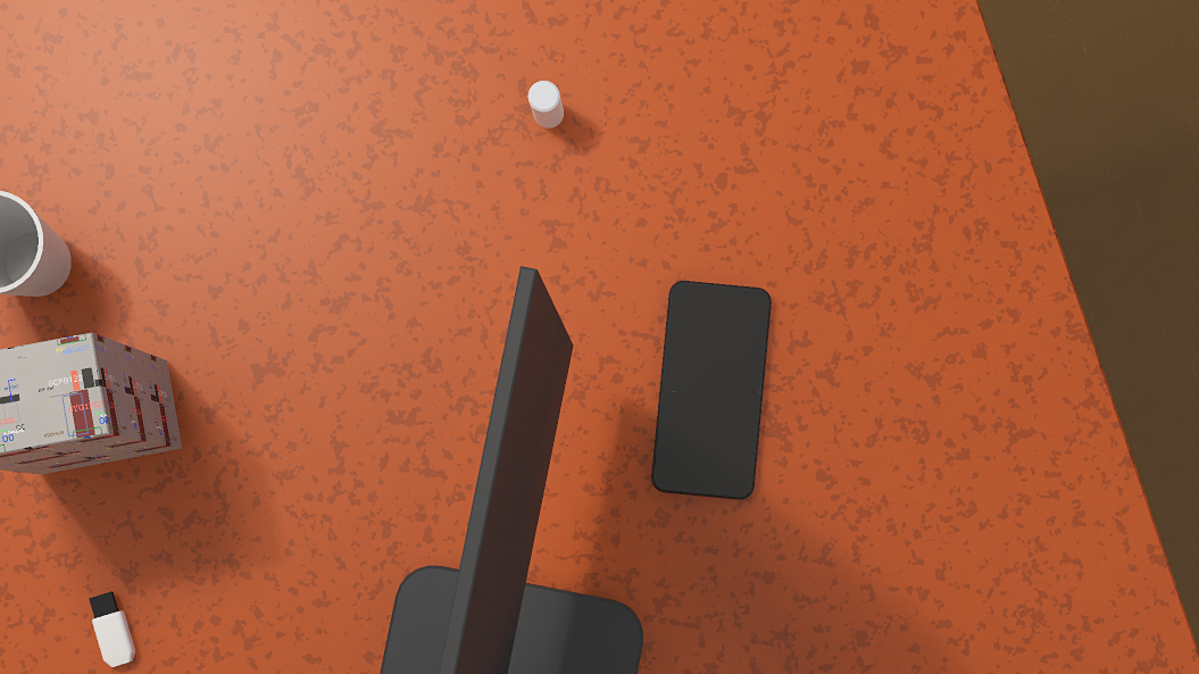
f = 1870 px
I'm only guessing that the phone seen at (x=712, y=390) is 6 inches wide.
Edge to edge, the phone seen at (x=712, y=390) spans 3 inches.
